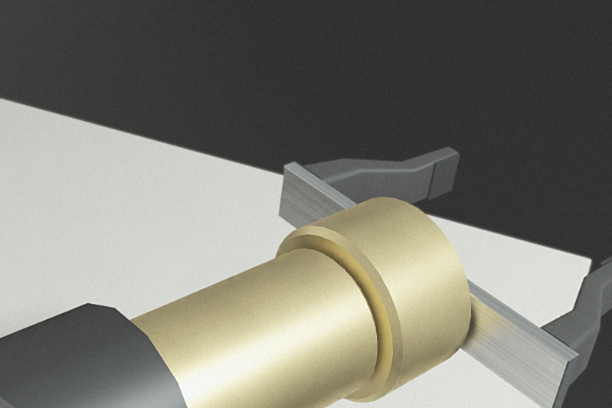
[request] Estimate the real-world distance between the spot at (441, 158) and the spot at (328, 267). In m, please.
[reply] 0.12 meters.
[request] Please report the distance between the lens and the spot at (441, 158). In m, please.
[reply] 0.43 meters.
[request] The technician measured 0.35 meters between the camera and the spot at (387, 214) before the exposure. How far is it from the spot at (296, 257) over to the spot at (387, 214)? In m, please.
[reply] 0.04 meters.
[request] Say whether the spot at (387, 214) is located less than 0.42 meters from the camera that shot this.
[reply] Yes.
